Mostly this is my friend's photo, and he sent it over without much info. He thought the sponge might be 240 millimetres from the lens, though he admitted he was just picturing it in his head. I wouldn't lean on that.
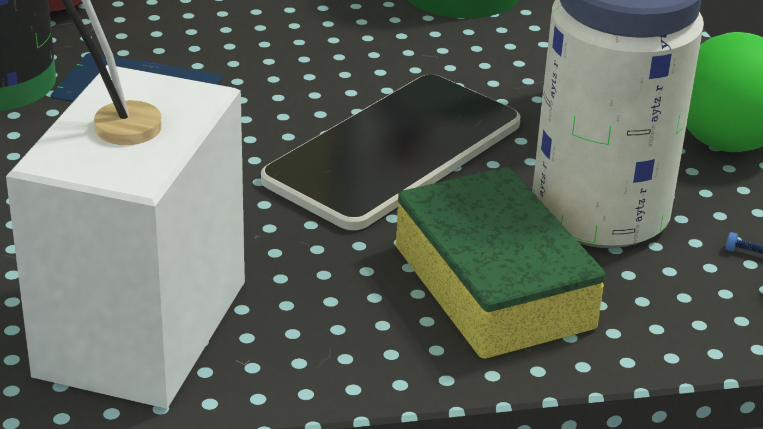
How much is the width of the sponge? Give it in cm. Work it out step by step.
Distance from the camera ≈ 74.2 cm
Edges: (439, 304), (555, 216)
Span in the image = √((555 − 439)² + (304 − 216)²) = 146 px
Focal length ≈ 1560 px
Actual span = distance from the camera × span in the image / focal length = 74.2 × 146 / 1560 = 6.9 cm
